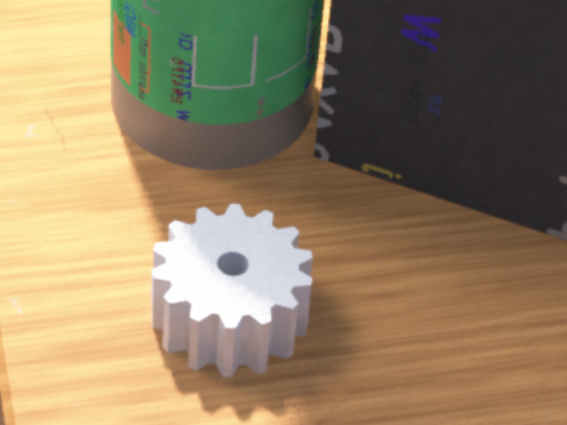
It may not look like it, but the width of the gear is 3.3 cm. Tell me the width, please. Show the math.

Physical span = 3.3 cm, as given
So the width is 3.3 cm.
